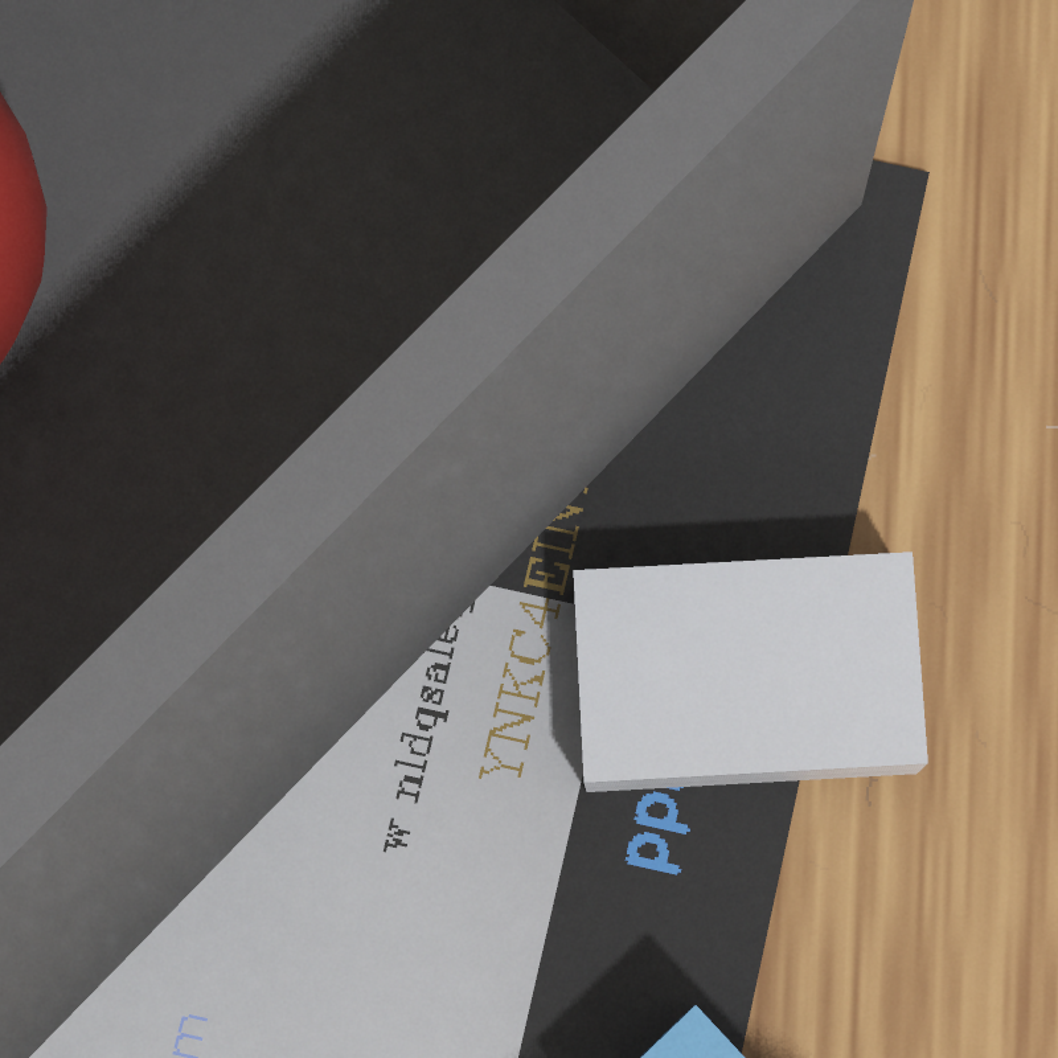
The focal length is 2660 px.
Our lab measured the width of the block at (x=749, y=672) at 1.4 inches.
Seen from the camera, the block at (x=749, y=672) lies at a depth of 16.7 inches.
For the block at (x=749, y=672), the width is 1.4 inches.
